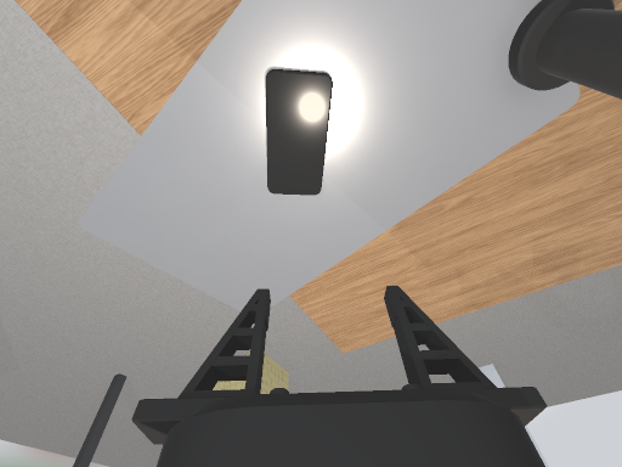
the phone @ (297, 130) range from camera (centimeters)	35
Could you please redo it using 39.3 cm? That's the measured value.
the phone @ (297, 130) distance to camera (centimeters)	39.3
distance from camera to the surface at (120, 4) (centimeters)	30.9
